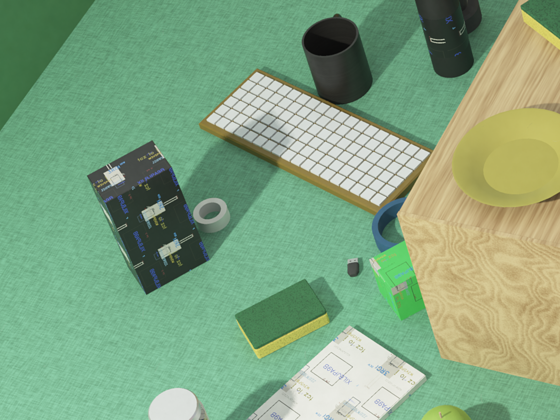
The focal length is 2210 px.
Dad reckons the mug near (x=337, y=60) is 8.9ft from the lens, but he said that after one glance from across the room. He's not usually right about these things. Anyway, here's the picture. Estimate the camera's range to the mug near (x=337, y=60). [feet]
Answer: ~10.3ft.
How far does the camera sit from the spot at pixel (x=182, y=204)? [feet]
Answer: ~9.8ft.
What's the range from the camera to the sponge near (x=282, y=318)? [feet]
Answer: ~9.6ft.
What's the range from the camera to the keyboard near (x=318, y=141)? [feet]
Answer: ~10.3ft.
